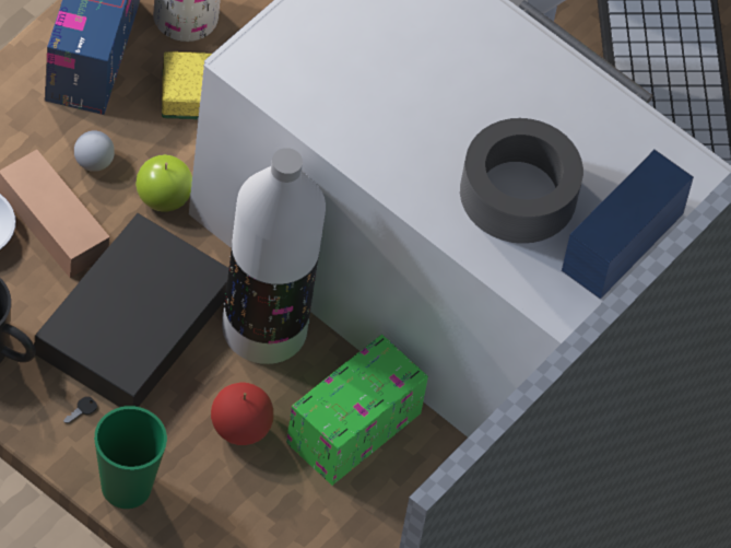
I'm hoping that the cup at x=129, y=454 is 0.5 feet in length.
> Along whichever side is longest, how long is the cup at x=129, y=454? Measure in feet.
0.3 feet
